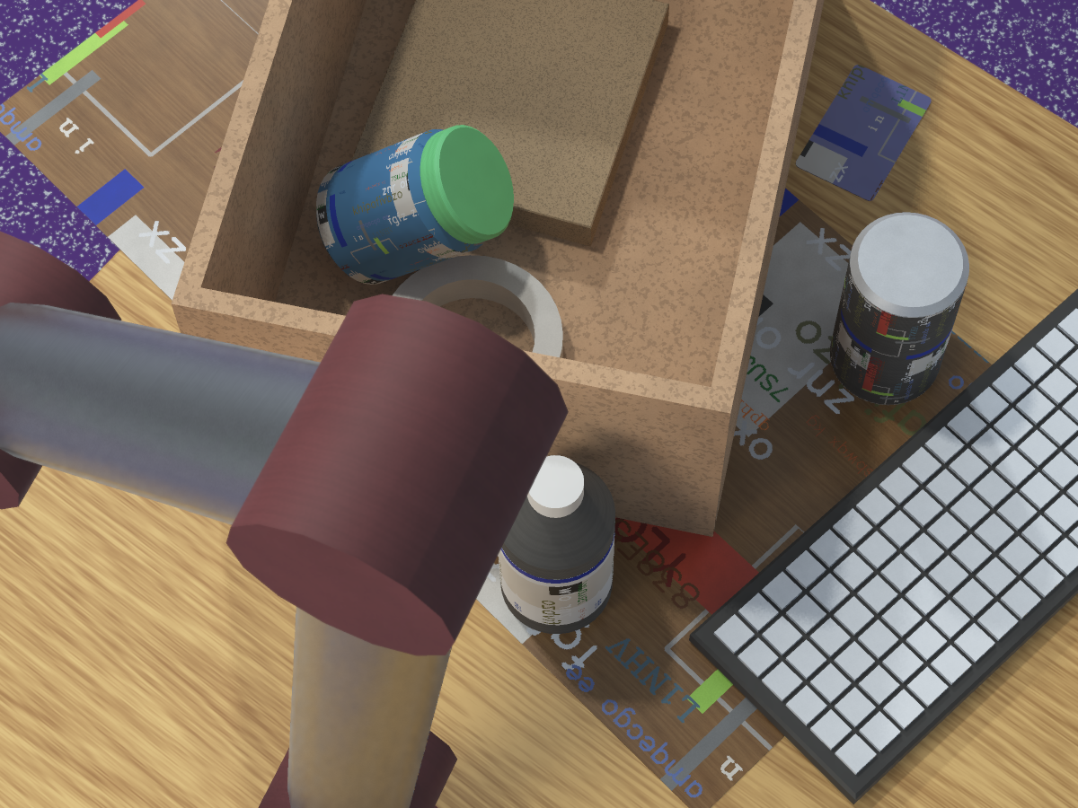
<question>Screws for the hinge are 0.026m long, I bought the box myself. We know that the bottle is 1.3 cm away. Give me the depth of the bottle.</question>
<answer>That 1.3 cm doesn't fit this picture. I'd estimate 1.3m.</answer>
